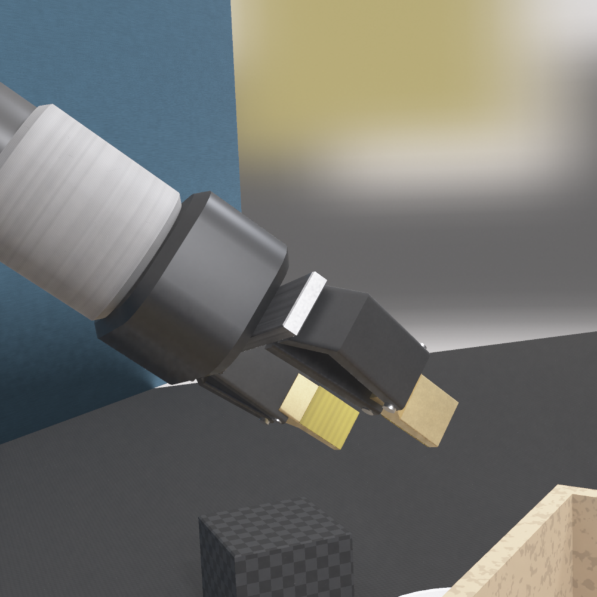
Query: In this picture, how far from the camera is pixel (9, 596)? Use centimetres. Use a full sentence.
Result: The distance between the lens and pixel (9, 596) is 247.8 cm.
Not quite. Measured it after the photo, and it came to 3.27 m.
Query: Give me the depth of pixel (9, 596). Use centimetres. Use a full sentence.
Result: Pixel (9, 596) has a depth from the camera of 327 cm.
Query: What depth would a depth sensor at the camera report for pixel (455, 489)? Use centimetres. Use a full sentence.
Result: Pixel (455, 489) has a depth from the camera of 413.1 cm.
